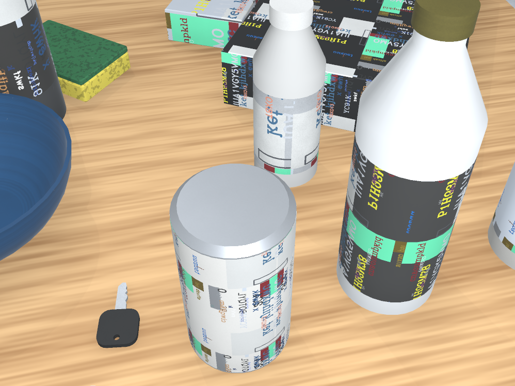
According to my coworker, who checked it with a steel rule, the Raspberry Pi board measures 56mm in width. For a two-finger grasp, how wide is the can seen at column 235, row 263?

Approx. 62mm

